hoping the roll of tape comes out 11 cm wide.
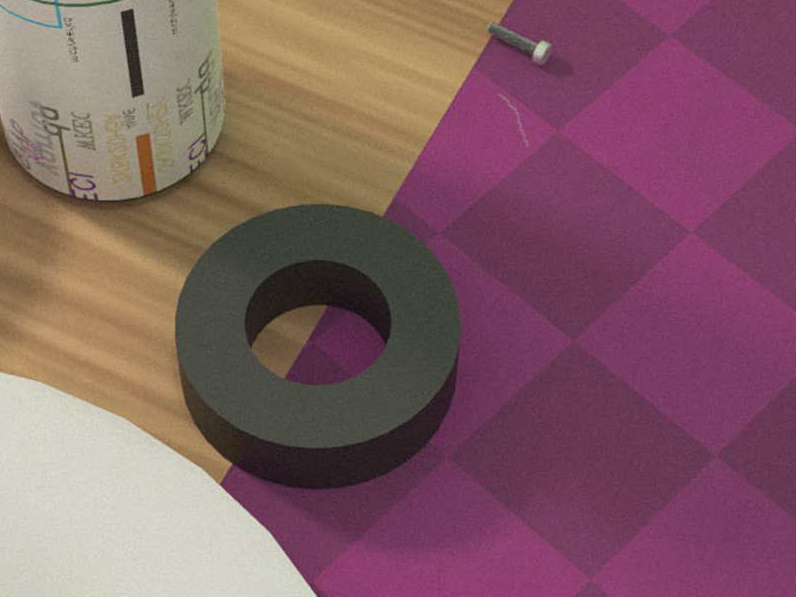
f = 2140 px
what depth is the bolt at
Roughly 52.7 cm from the viewpoint.
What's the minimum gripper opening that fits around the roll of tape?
6.1 cm, roughly.
